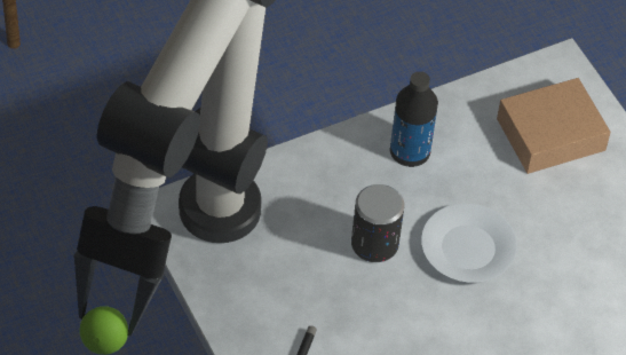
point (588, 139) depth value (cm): 327
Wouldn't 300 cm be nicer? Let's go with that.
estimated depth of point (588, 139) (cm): 327
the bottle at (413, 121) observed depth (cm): 319
